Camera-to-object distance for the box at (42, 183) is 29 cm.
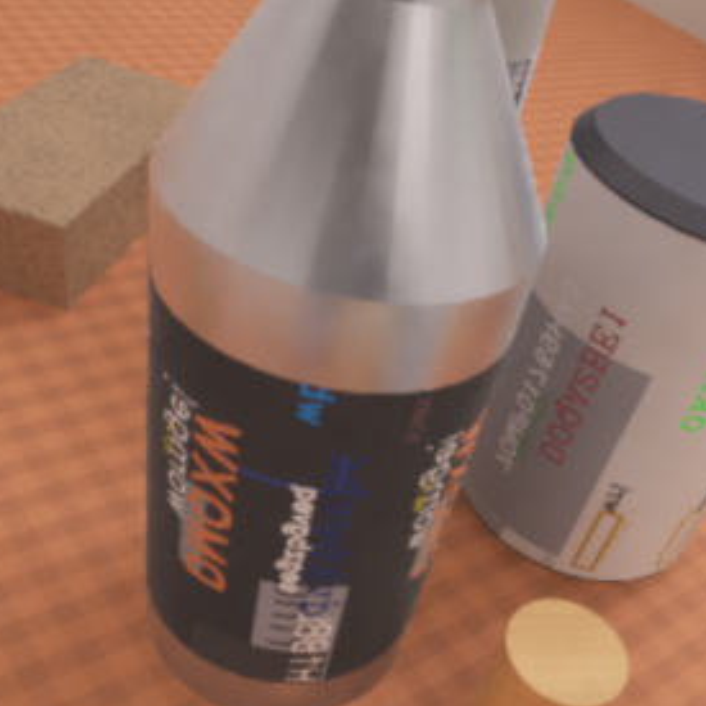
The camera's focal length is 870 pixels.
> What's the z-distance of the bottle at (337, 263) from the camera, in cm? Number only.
12
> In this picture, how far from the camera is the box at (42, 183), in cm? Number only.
29
